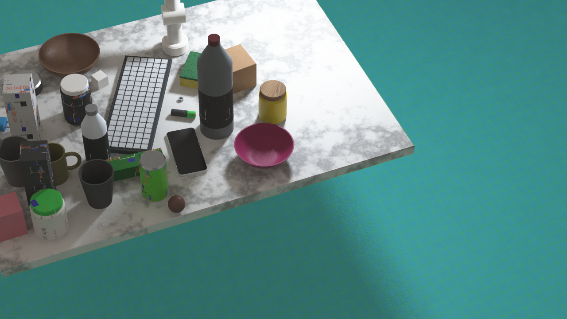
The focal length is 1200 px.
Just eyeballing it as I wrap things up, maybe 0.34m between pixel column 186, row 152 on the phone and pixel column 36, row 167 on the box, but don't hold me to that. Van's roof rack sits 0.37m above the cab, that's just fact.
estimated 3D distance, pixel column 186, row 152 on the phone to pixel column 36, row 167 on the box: 0.43m
